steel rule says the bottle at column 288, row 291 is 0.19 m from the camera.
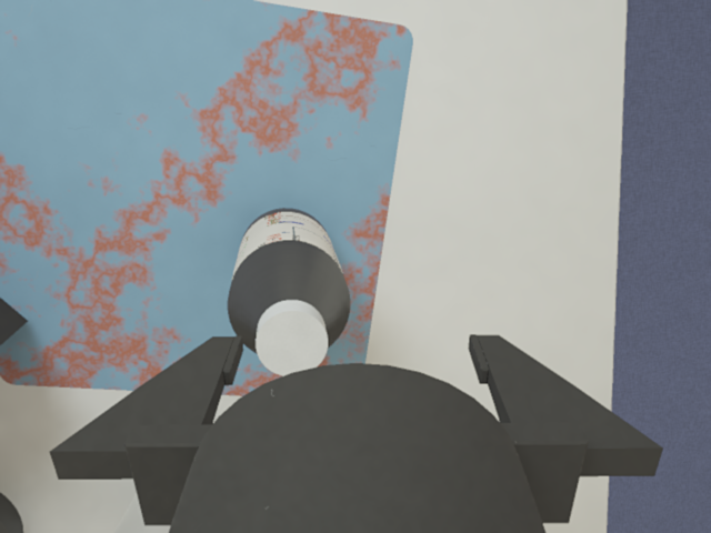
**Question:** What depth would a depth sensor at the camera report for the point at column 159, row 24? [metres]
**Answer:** 0.249 m.

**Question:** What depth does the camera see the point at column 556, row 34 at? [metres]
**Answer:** That's 0.274 m.

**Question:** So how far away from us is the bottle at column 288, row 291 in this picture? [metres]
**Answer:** No need to estimate: it's 0.19 m.

